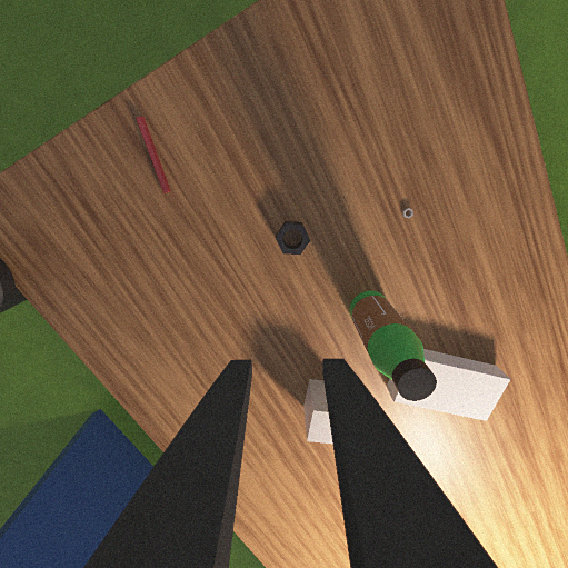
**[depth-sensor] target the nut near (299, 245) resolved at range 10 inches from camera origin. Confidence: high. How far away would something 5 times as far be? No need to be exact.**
50 inches.

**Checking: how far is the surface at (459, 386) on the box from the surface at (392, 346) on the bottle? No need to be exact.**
5 inches.

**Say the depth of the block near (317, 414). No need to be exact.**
11 inches.

